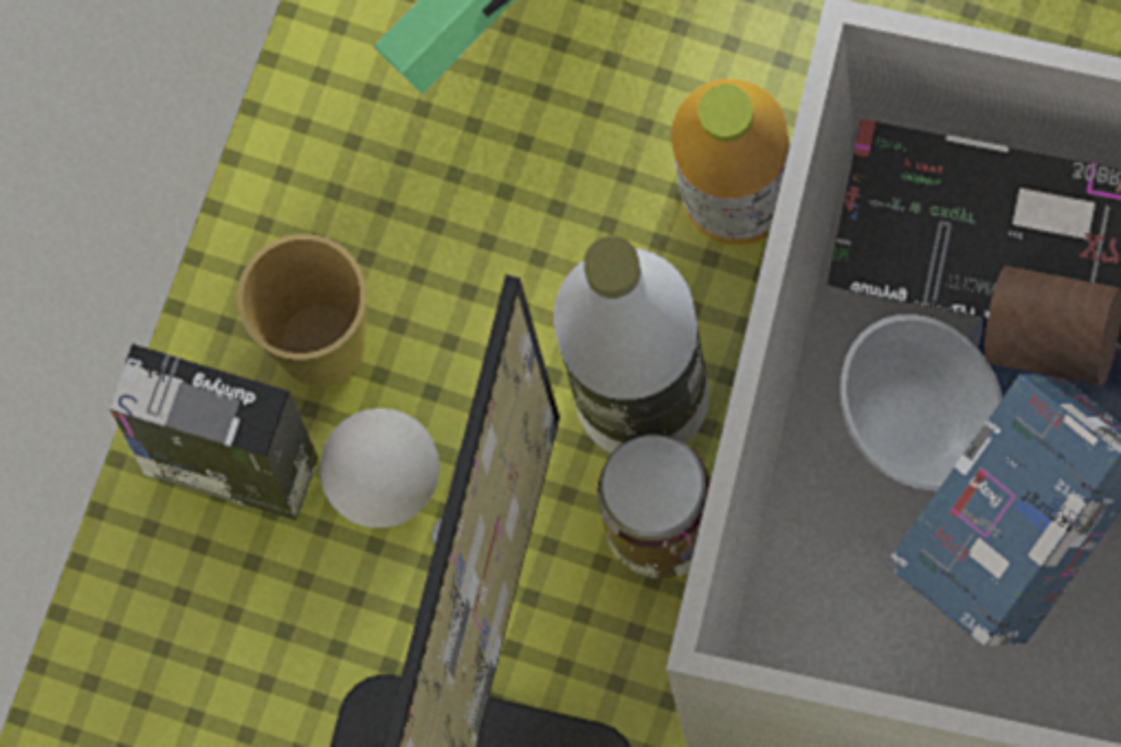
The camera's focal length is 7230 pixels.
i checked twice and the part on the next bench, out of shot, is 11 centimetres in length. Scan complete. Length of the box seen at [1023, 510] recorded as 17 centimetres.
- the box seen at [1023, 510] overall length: 17 centimetres
